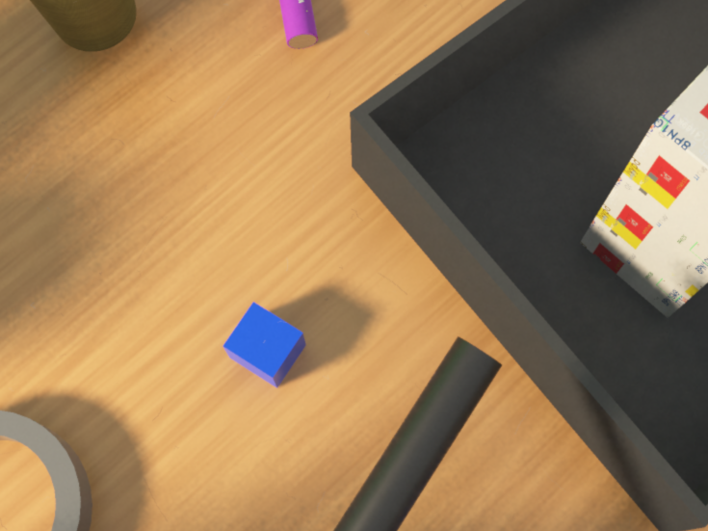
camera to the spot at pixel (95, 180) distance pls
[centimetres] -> 61.8
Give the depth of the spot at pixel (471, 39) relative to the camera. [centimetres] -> 55.8
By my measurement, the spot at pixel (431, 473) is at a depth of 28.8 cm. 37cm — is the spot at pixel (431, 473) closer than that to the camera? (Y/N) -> Y
